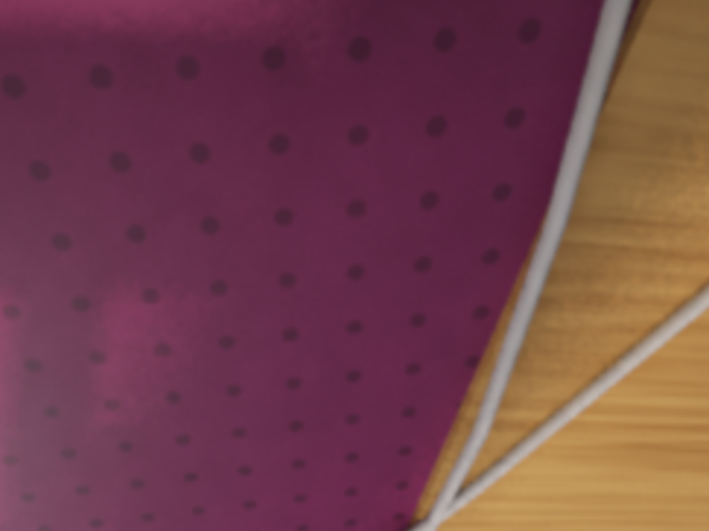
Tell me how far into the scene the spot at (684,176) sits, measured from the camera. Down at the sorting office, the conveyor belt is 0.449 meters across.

0.137 meters

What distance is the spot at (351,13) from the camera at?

0.111 meters

